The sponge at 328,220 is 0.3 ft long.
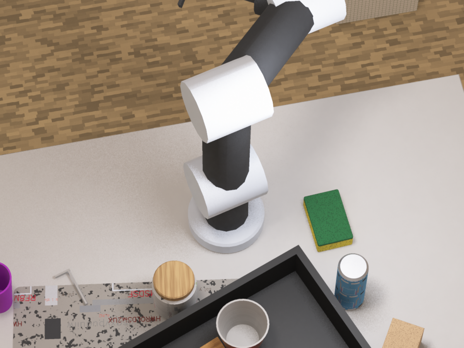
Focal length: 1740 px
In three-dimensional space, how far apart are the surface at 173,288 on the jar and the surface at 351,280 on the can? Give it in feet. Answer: Roughly 0.9 ft
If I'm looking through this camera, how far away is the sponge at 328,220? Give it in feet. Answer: Roughly 8.9 ft
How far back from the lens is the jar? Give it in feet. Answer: Roughly 8.5 ft
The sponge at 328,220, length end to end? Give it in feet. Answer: 0.3 ft
